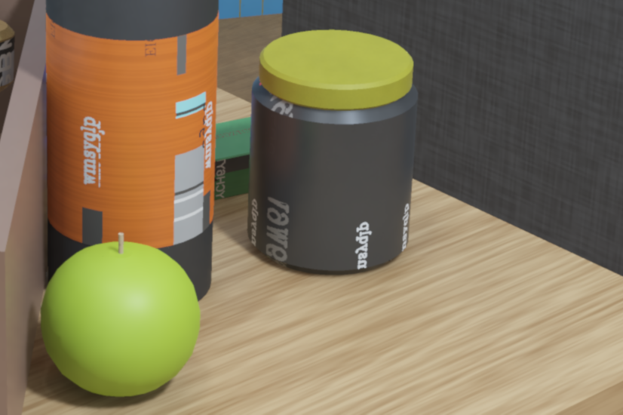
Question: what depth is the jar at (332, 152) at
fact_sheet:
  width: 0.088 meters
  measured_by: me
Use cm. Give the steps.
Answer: Physical size ≈ 8.8 cm (from the question)
Endpoints: (249, 149), (413, 155)
Size in pixels = √((413 − 249)² + (155 − 149)²) = 164 px
Focal length ≈ 2210 px
Distance from the camera = focal length × physical size / size in pixels = 2210 × 8.8 / 164 = 118.6 cm
